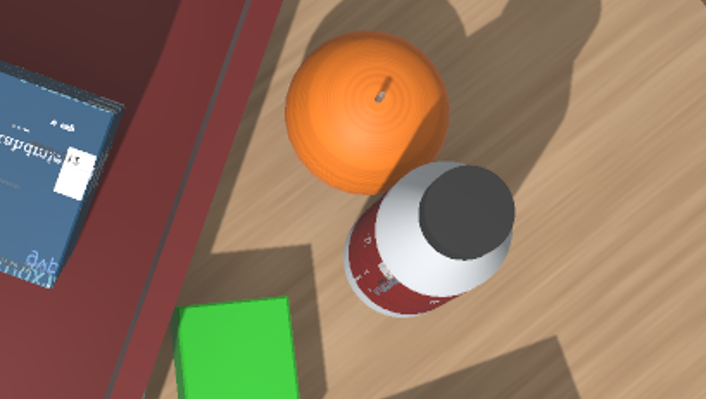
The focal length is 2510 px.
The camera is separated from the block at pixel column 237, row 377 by 0.91 metres.
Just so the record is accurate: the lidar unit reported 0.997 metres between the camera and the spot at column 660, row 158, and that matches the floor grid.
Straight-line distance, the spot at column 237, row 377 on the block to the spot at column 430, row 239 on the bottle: 0.12 metres.
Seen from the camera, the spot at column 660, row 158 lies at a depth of 0.997 metres.
